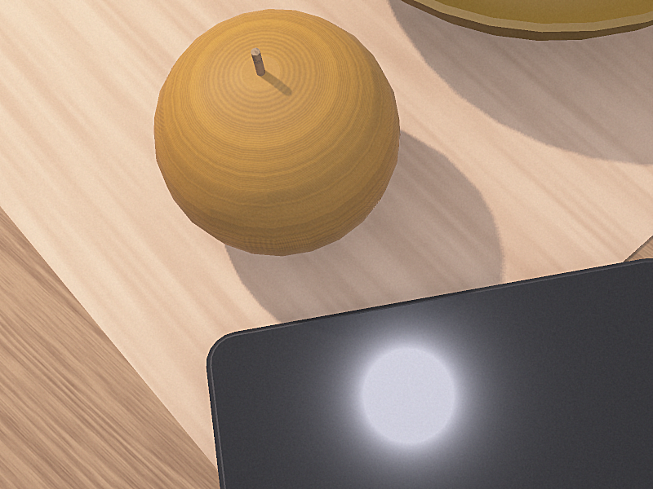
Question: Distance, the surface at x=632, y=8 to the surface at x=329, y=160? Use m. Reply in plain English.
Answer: From the surface at x=632, y=8 to the surface at x=329, y=160 it is 0.13 meters.

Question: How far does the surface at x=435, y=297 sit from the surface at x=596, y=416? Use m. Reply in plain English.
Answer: In the real scene, the surface at x=596, y=416 and the surface at x=435, y=297 are separated by 0.059 meters, point to point.

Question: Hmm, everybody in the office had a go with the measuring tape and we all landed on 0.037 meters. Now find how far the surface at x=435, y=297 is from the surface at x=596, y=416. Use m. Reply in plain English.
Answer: Measured in 3D, the distance from the surface at x=596, y=416 to the surface at x=435, y=297 is 0.037 meters.

